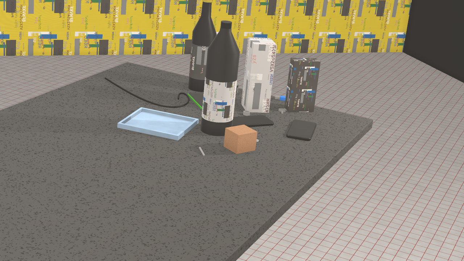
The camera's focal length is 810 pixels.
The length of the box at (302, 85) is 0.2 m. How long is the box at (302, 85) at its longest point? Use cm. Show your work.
Actual span = 20.0 cm, as given
There's nothing to calculate: the length is 20.0 cm.
